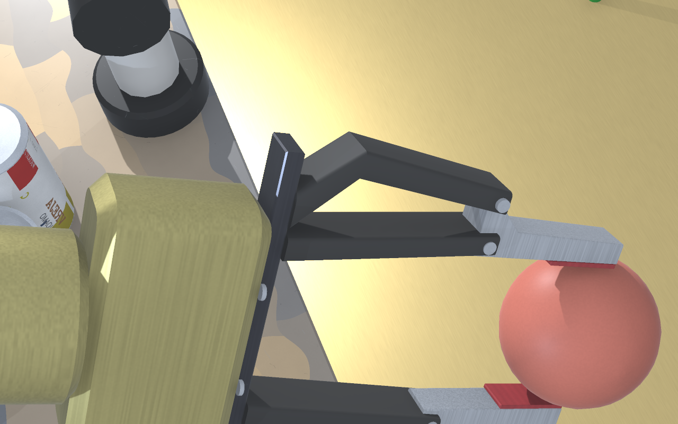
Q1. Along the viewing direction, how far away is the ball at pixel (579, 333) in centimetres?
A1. That's 35.1 centimeters.

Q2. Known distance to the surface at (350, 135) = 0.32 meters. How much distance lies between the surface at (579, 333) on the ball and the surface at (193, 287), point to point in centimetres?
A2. I get 13.4 centimeters.

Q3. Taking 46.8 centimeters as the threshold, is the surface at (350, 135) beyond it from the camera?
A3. no

